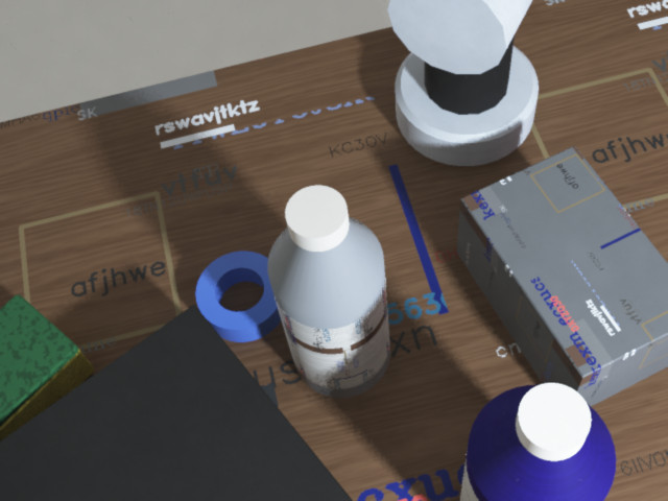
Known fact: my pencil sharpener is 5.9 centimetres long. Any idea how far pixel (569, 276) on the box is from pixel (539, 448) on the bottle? 16.7 centimetres
